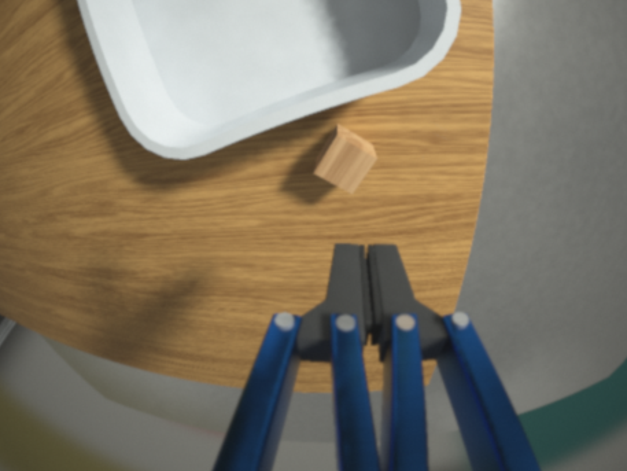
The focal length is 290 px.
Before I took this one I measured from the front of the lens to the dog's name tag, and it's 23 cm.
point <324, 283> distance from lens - 29 cm
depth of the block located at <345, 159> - 18 cm
